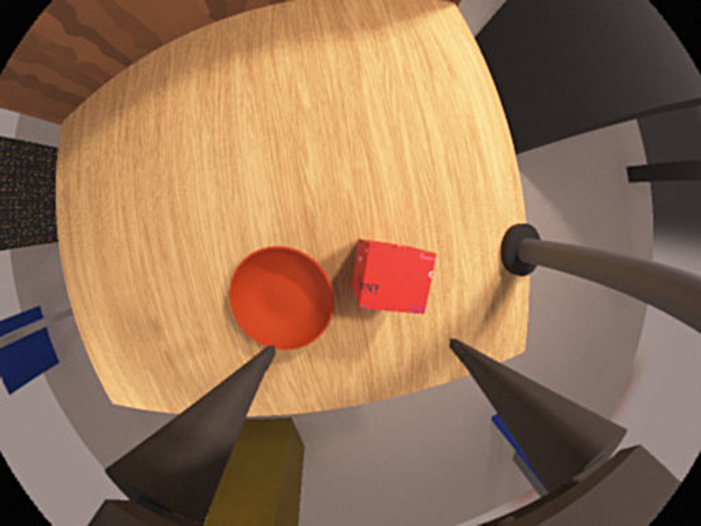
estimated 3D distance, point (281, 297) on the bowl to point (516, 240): 37.5 centimeters.
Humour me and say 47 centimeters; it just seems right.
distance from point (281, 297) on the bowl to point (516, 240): 37.5 centimeters.
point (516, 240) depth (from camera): 33.5 centimeters.
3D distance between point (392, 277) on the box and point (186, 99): 42.5 centimeters.
